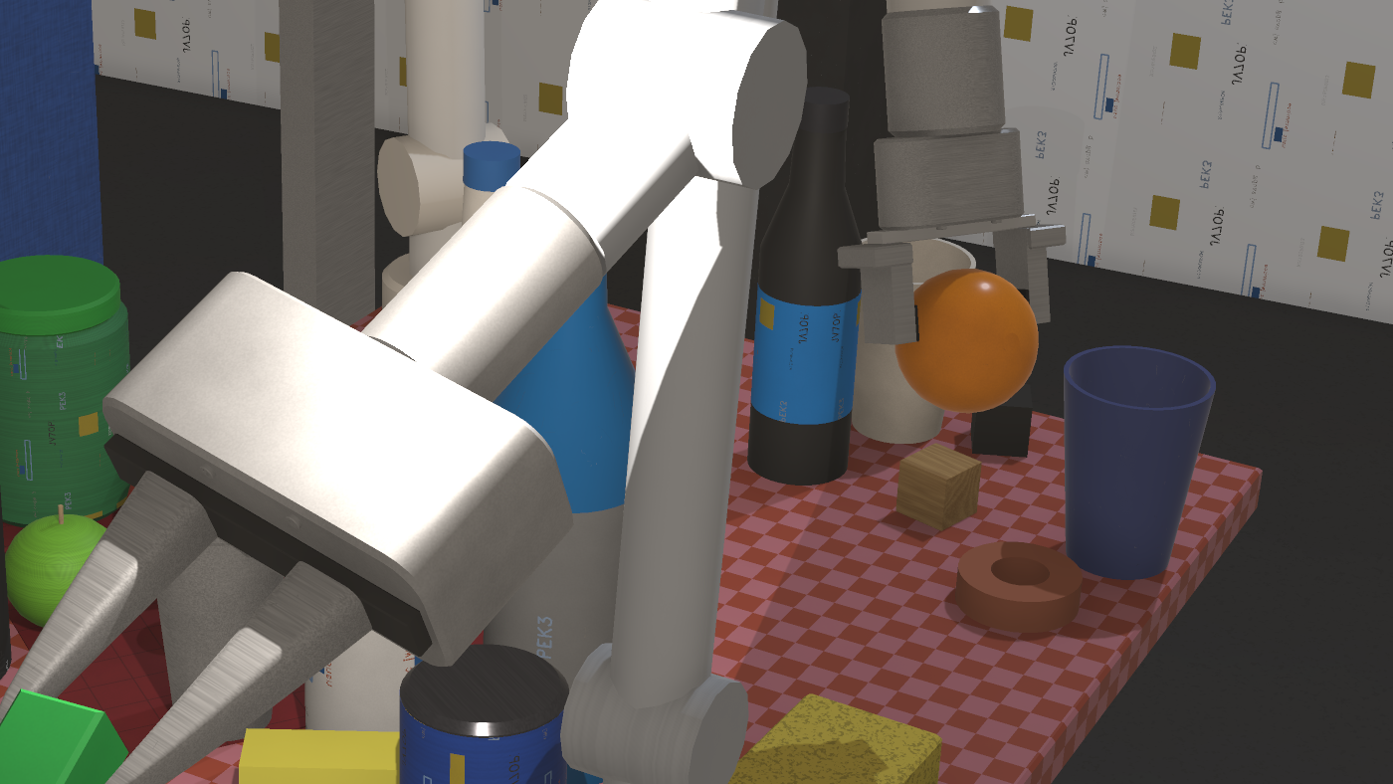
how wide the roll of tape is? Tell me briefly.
roughly 0.07 meters
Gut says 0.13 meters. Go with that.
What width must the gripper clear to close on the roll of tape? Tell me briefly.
Somewhere near 0.07 meters.
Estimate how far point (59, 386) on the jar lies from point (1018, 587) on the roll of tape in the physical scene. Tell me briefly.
Somewhere around 0.53 meters.
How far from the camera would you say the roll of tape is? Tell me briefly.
Its depth is about 1.52 meters.
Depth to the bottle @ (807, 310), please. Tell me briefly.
It's about 1.61 meters away.
